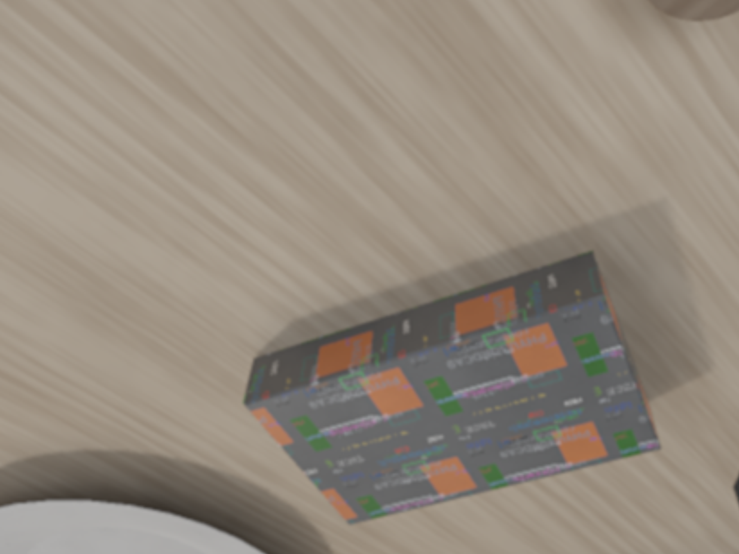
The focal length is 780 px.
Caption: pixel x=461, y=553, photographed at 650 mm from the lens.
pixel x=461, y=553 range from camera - 650 mm
